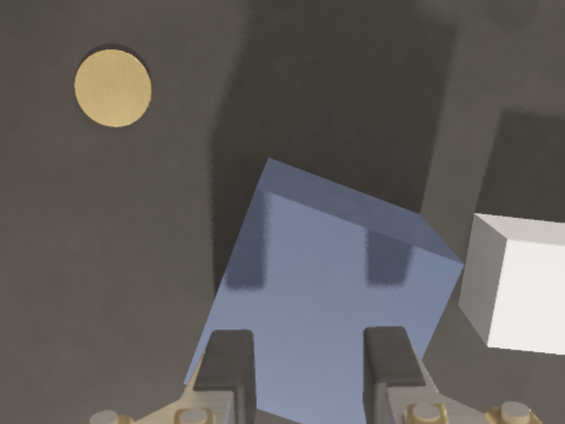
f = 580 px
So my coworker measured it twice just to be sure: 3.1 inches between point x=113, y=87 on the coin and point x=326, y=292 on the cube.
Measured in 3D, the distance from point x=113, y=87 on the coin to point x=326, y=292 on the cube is 3.1 inches.
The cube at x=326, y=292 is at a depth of 4.6 inches.
